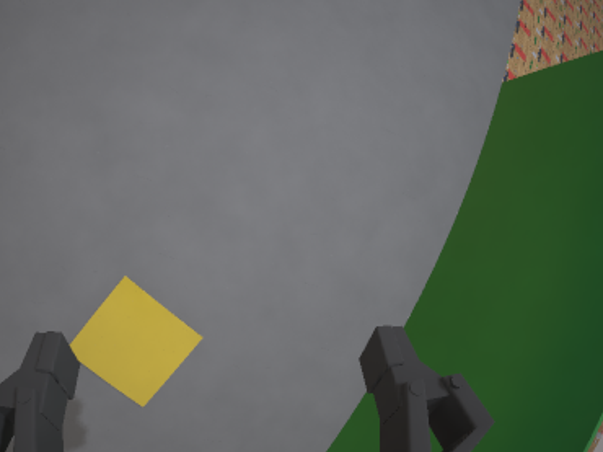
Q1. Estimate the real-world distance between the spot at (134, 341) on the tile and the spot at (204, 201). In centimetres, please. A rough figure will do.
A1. roughly 16 cm

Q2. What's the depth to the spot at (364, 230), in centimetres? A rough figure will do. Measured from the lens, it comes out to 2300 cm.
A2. Roughly 43 cm. The 2300 cm figure must have the wrong number or unit.

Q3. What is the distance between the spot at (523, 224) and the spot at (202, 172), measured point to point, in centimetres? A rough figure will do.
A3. roughly 61 cm

